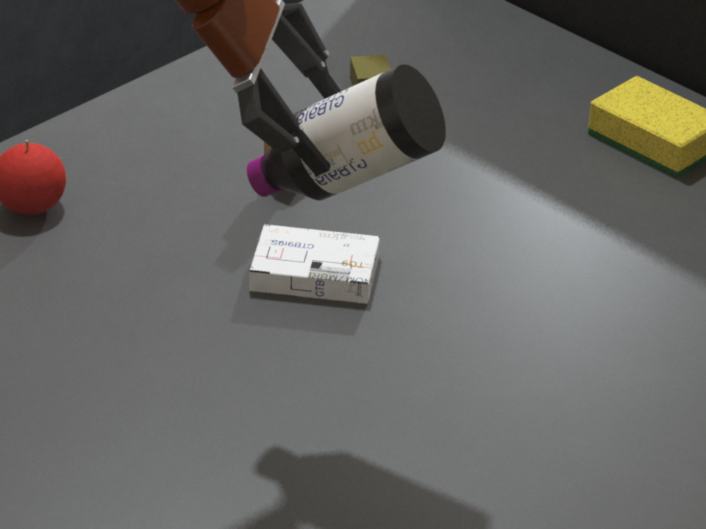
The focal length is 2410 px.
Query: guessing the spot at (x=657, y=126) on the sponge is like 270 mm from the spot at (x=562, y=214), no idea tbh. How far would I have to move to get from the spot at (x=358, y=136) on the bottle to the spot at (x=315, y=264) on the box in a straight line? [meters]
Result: Approx. 0.3 meters.
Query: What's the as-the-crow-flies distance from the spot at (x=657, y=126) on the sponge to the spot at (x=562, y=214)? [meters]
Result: Approx. 0.13 meters.
